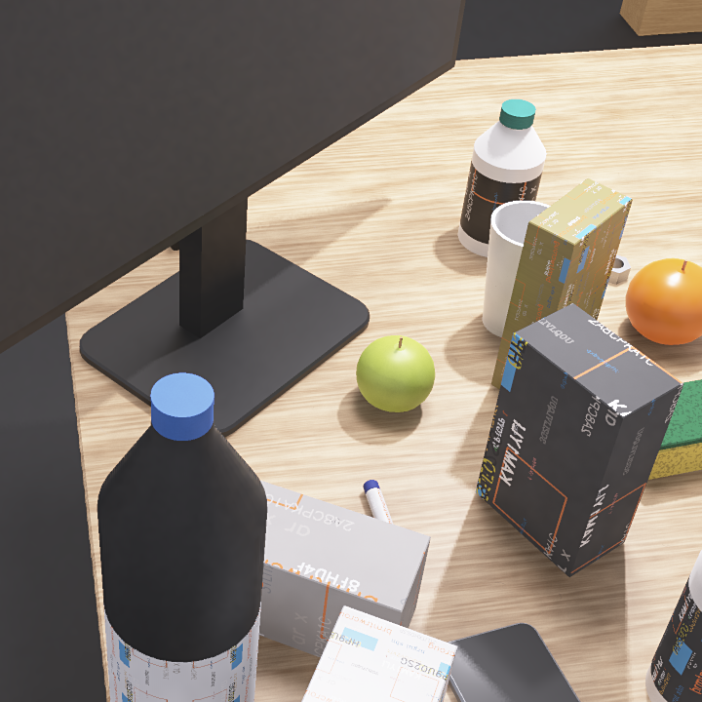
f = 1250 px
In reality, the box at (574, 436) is 112 mm wide.
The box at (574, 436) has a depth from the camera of 836 mm.
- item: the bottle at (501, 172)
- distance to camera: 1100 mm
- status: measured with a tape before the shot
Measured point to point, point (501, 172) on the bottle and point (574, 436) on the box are 348 mm apart.
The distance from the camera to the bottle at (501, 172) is 1100 mm.
